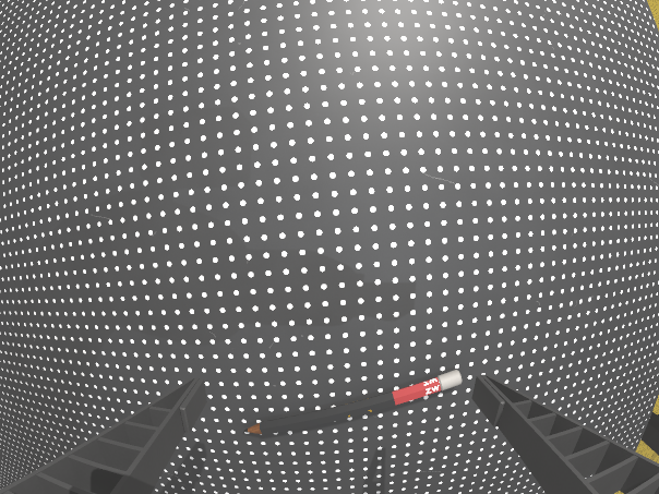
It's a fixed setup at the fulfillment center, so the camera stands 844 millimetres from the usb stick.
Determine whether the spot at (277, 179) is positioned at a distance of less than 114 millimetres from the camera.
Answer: No.
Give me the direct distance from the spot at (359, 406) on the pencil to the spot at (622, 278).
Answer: It's about 228 millimetres.
